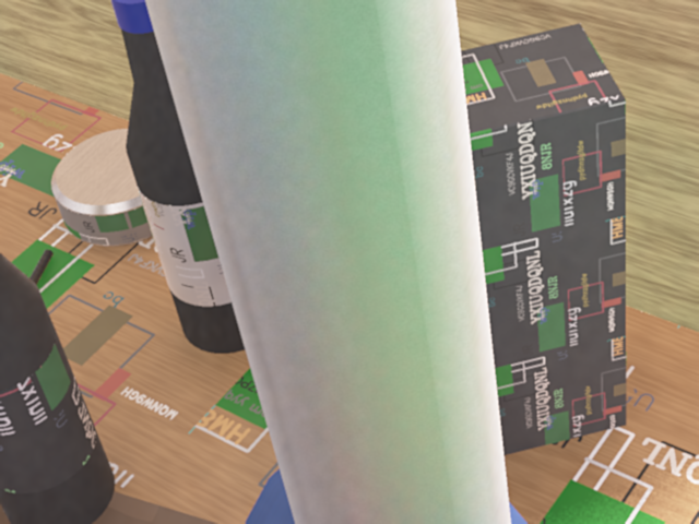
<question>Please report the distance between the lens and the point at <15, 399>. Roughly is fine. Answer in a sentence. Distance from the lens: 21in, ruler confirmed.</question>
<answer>Measured from the camera, the point at <15, 399> is 21in away.</answer>
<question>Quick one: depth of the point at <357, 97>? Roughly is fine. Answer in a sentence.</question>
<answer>The point at <357, 97> is at a depth of 11in.</answer>
